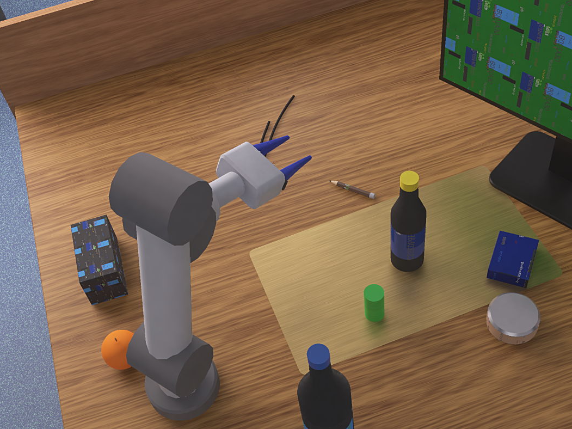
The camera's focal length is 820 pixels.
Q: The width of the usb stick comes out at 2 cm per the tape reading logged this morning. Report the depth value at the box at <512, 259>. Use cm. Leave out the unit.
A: 144.8
